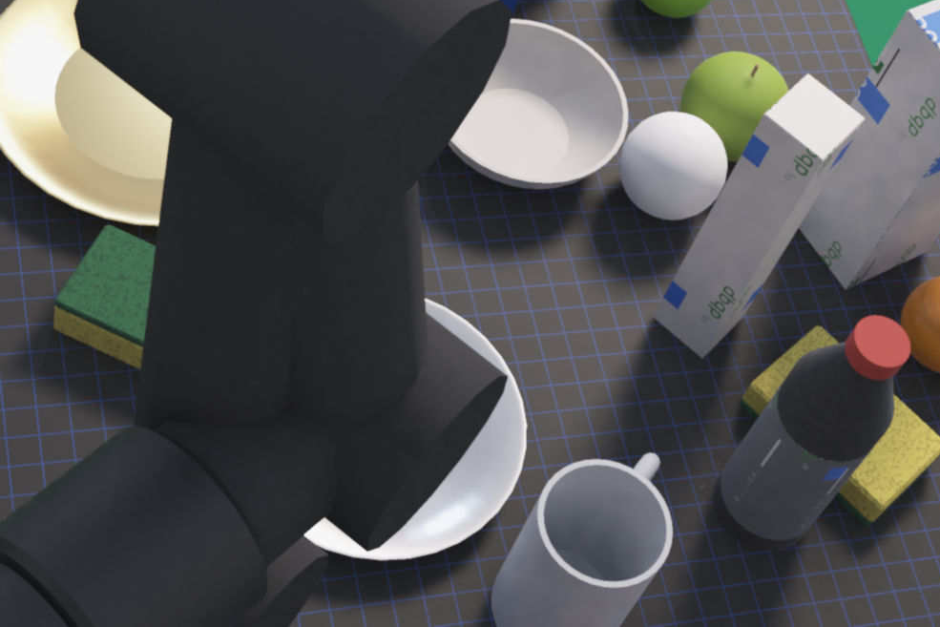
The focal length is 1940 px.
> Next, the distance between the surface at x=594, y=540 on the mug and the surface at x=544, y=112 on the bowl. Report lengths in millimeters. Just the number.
309
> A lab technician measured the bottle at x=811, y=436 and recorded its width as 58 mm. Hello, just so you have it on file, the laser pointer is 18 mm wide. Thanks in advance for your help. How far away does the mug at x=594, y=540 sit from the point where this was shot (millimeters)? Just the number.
1052
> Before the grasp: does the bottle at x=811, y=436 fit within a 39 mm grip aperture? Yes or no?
no
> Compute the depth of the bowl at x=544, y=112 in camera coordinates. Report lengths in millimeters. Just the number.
1246
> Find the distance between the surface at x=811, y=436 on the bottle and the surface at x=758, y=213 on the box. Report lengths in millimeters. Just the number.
131
